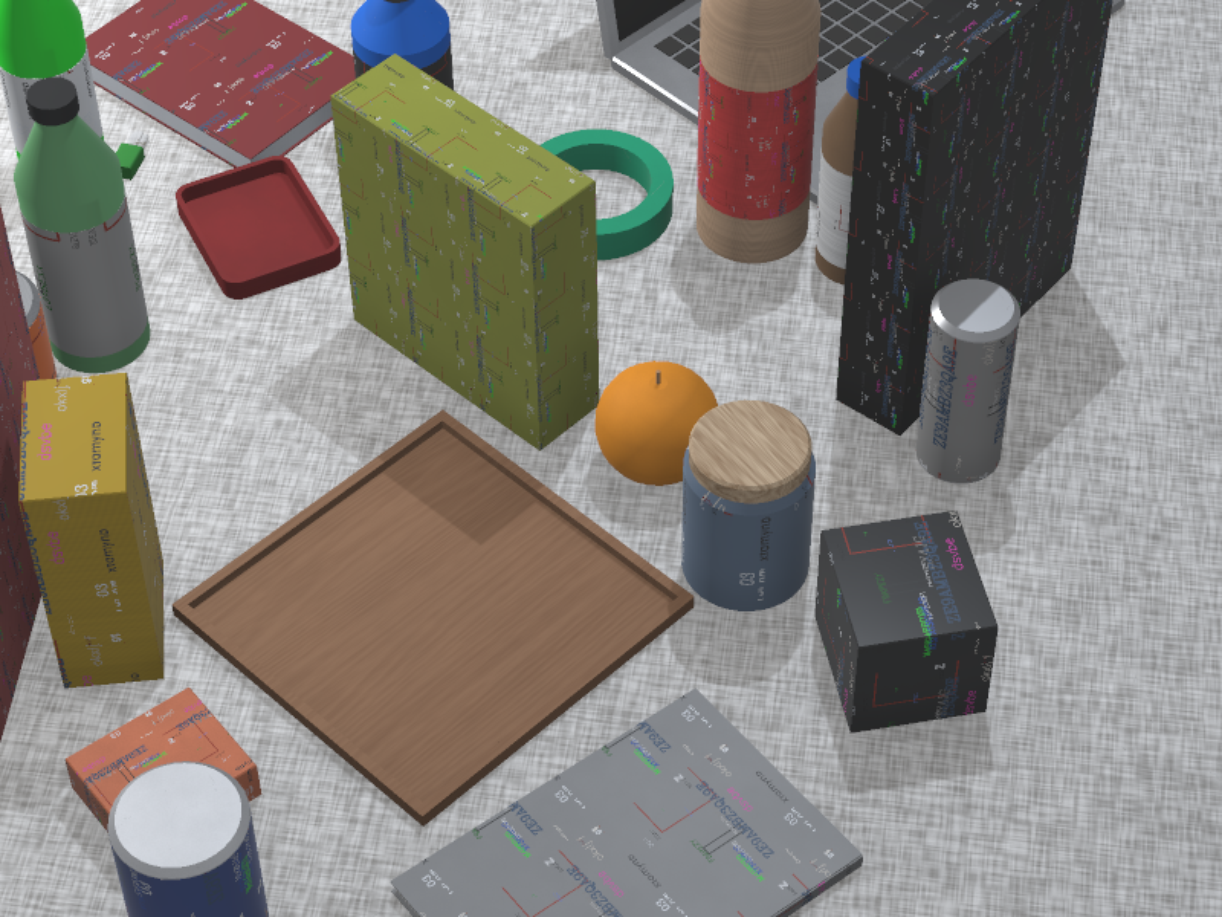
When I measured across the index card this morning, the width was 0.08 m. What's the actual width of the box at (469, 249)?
0.2 m.
